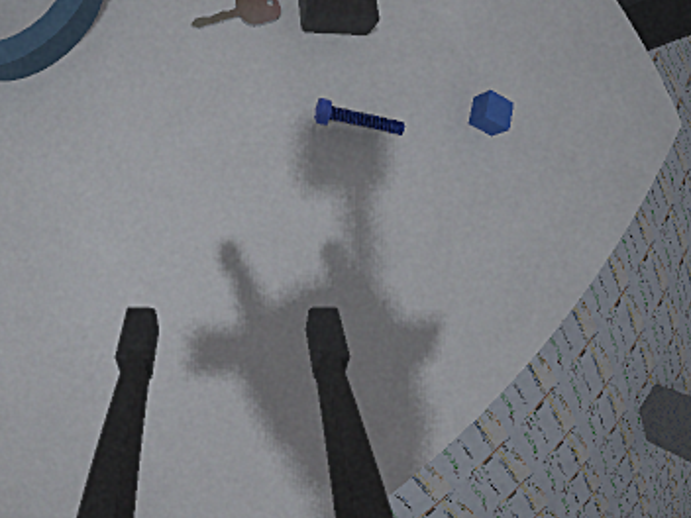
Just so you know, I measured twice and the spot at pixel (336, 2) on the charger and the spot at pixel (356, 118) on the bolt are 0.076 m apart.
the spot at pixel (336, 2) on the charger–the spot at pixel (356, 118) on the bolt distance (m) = 0.076
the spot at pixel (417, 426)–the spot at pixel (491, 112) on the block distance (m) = 0.23
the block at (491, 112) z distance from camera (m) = 0.277
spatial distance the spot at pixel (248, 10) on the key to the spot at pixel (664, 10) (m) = 1.88
